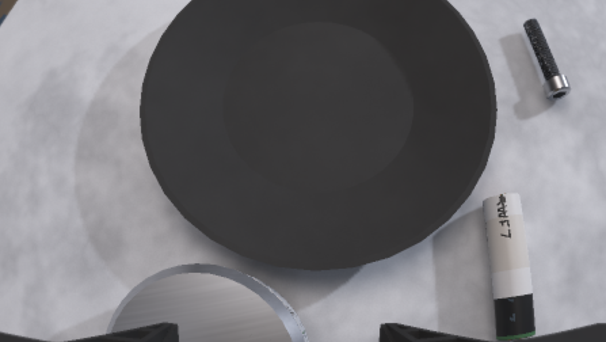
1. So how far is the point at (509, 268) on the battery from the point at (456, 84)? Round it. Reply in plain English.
Around 0.09 metres, point to point.
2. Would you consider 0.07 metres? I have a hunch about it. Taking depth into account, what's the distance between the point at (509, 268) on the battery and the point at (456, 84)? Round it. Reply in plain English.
~0.09 metres
